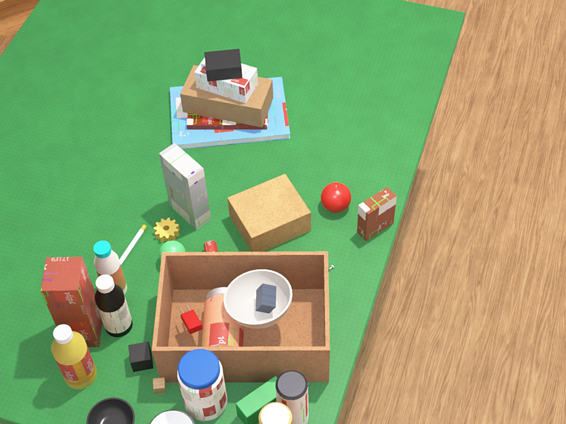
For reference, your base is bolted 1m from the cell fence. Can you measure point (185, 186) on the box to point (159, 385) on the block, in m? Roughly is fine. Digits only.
0.4
